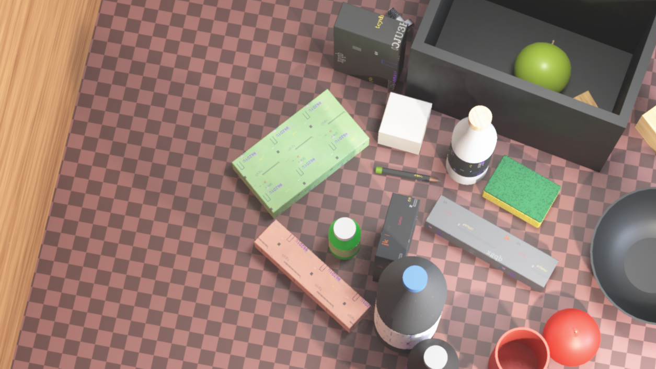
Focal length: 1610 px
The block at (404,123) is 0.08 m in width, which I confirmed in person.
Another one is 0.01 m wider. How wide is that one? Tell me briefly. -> It works out to 0.09 m.
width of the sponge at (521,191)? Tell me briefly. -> For the sponge at (521,191), the width is 0.12 m.
